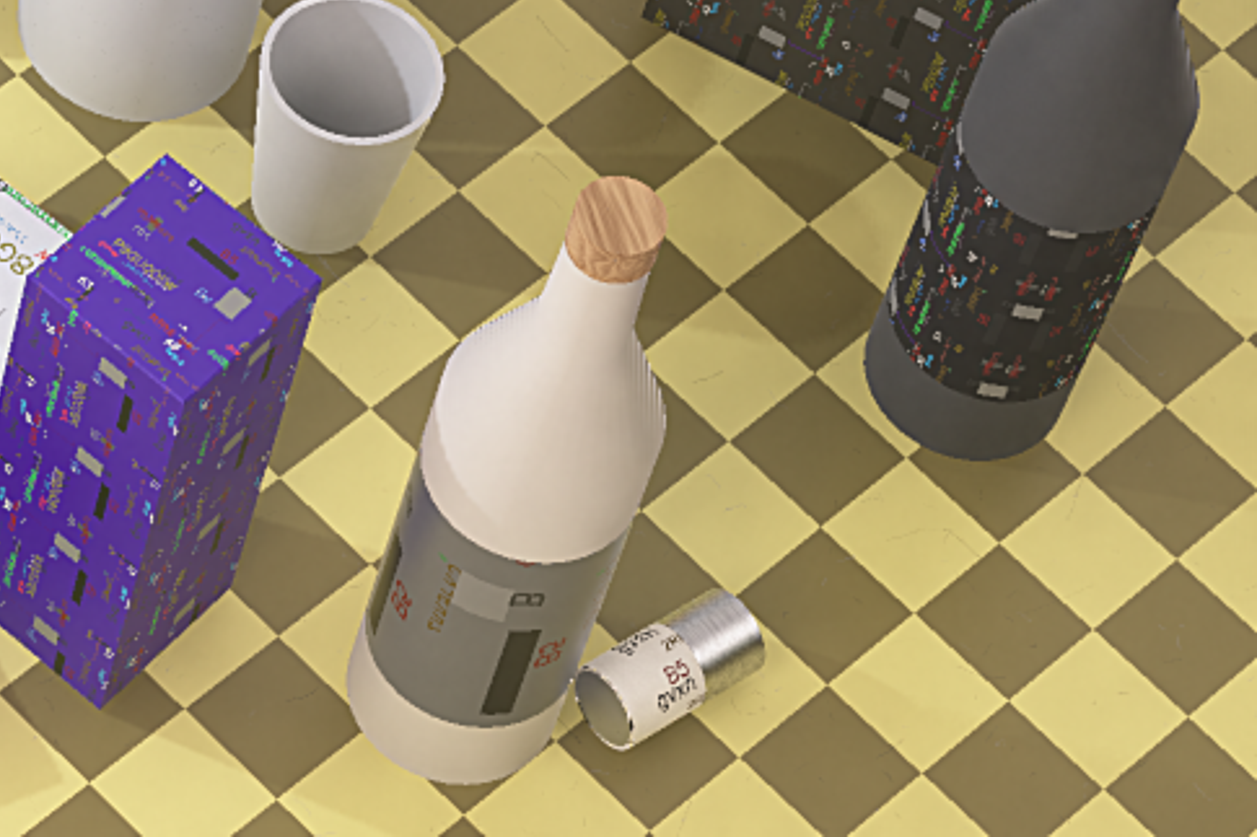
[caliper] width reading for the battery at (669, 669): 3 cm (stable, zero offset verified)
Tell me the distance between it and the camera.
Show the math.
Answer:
Physical span ≈ 3.0 cm (your figure)
Edge pixels: (646, 630), (693, 708)
Apparent span = √((693 - 646)² + (708 - 630)²) = 91 px
Focal length ≈ 7220 px
Distance from the camera = focal length · physical span / apparent span = 7220 · 3.0 / 91 = 238.0 cm
